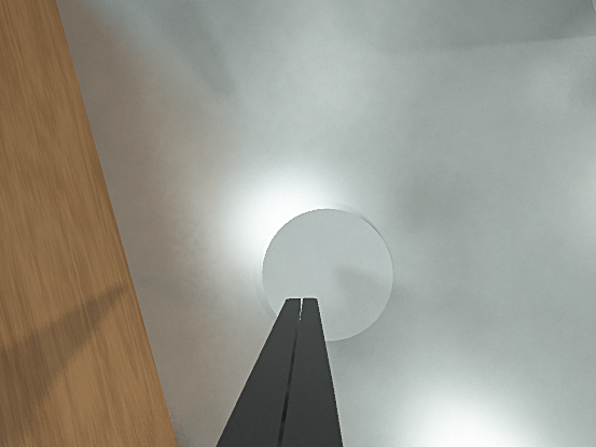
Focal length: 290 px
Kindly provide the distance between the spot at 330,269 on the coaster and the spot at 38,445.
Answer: 167 mm.
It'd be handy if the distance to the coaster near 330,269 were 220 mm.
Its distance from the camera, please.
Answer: 204 mm.
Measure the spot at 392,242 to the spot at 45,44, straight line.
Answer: 290 mm.
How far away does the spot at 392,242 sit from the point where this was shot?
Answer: 199 mm.
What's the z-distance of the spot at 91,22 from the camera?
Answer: 239 mm.
